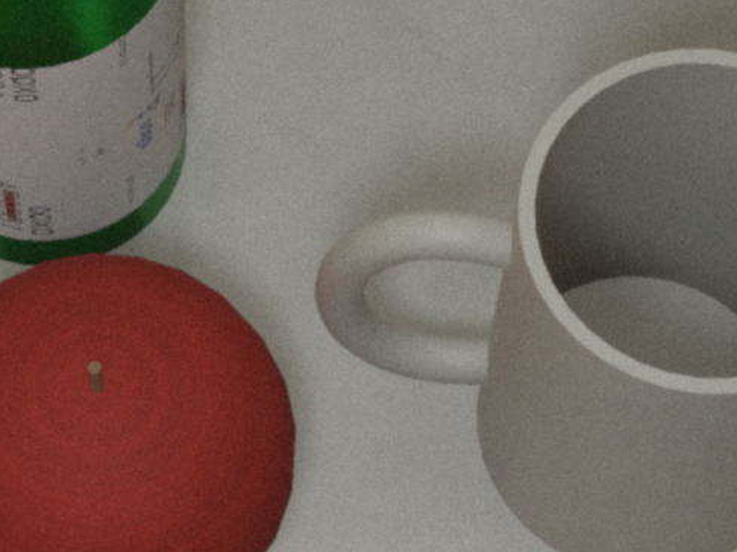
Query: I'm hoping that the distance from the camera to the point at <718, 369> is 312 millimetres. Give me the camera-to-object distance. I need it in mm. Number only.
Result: 737
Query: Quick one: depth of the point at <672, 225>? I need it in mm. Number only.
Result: 717
